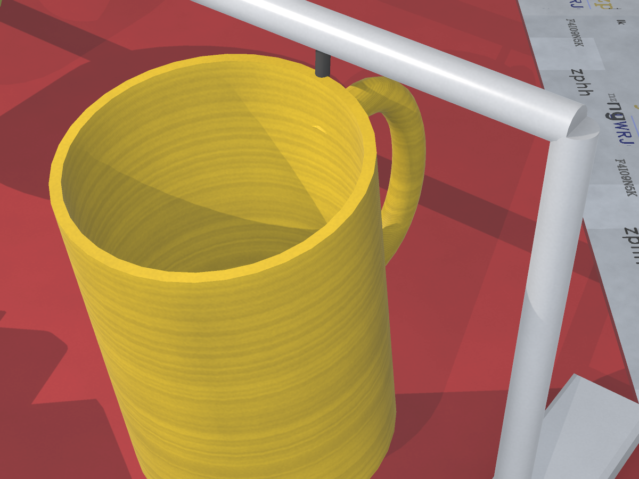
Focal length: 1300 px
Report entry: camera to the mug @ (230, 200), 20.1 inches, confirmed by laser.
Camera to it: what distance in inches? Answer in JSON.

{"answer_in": 20.1}

